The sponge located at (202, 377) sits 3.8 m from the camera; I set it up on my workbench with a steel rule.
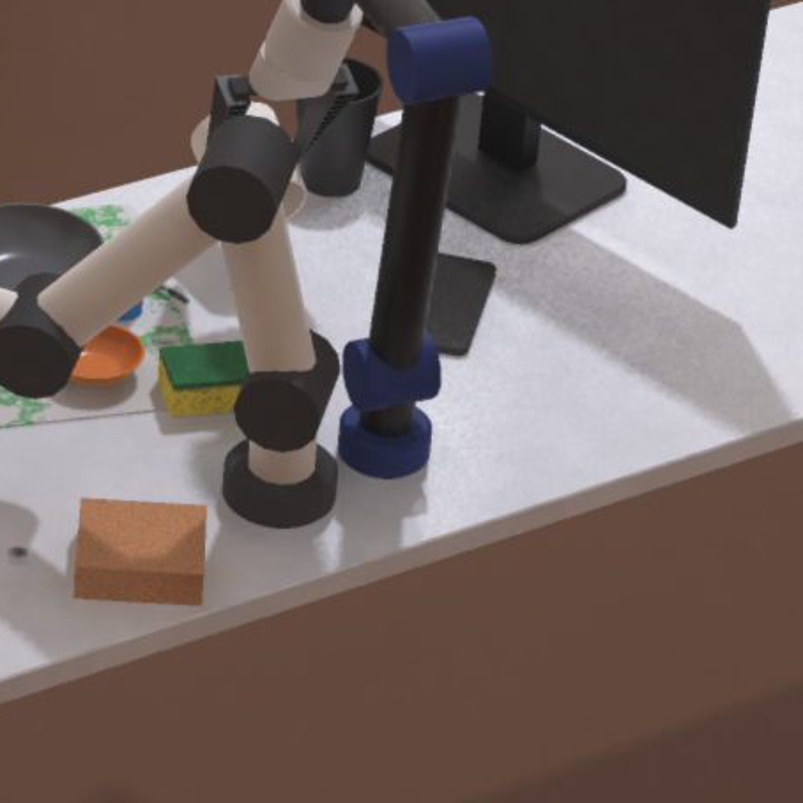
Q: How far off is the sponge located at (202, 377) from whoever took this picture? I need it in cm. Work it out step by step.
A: Depth ≈ 380.0 cm (given)
There's nothing to calculate: the depth is 380.0 cm.
